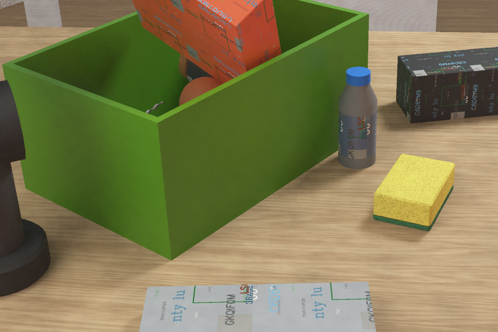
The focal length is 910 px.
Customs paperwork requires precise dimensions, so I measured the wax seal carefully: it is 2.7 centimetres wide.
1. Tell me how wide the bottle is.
My estimate is 4.8 centimetres.
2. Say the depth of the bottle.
The bottle sits about 113 centimetres away.
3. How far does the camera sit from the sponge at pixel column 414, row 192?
Roughly 104 centimetres from the viewpoint.
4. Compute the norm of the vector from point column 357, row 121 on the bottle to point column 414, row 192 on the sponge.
About 13.5 centimetres.
